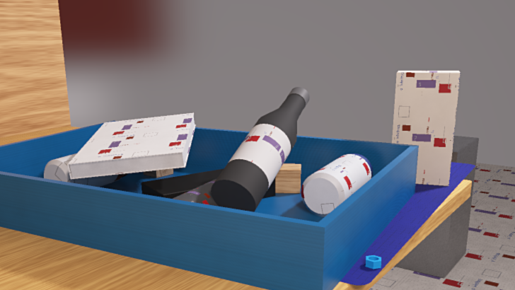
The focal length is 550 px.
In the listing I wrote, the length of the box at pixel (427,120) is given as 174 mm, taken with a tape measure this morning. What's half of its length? 87 mm.
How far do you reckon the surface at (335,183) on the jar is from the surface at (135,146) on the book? Around 291 mm.
